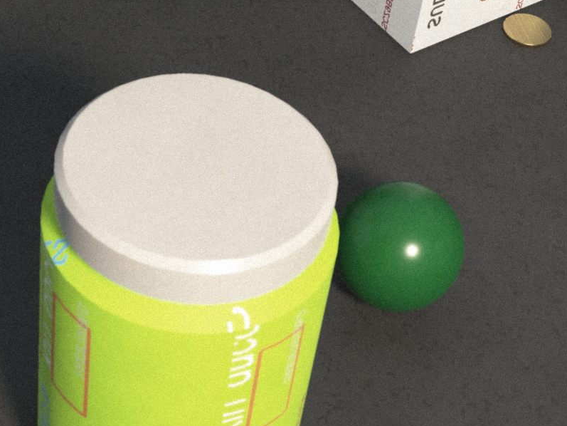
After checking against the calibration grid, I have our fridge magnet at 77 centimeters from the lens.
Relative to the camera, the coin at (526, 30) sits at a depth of 62.4 centimeters.
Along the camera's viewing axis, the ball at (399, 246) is 48.2 centimeters out.
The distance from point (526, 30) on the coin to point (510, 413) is 19.5 centimeters.
